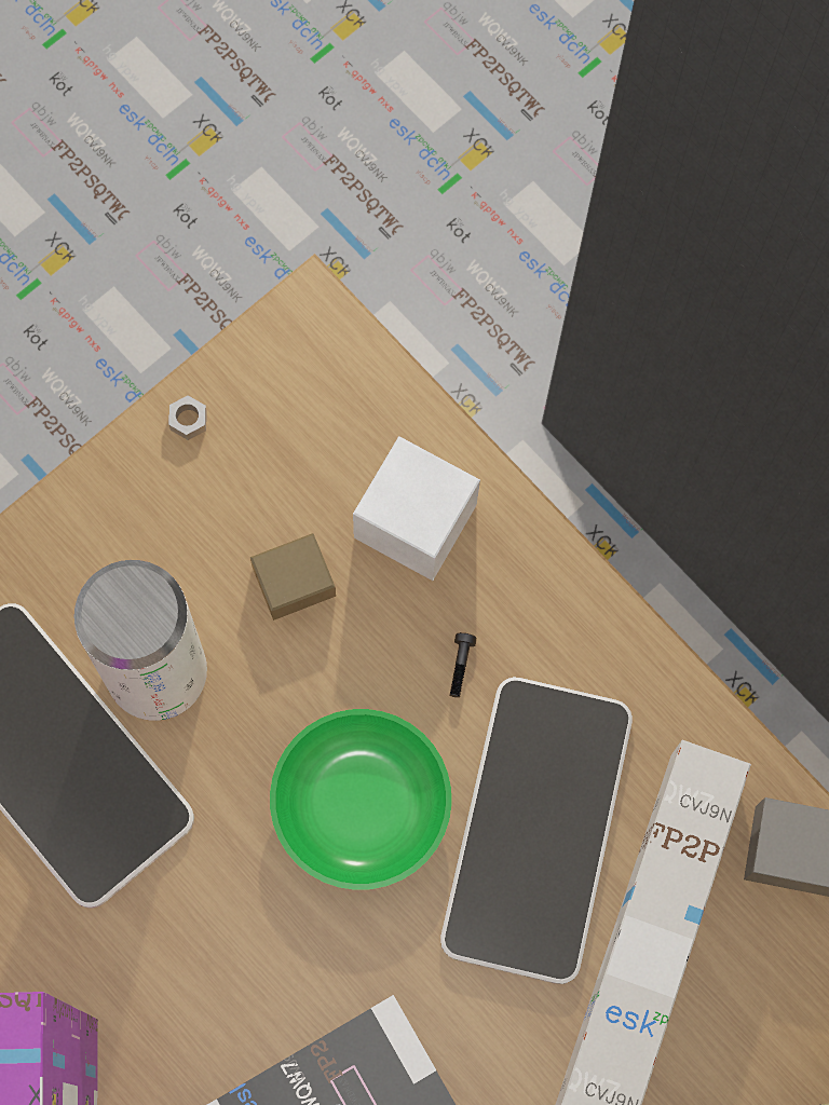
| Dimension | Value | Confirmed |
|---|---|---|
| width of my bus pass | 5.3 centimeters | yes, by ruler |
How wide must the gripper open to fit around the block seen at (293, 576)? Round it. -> ~4 centimeters.
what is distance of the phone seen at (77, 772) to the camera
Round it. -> ~116 centimeters.
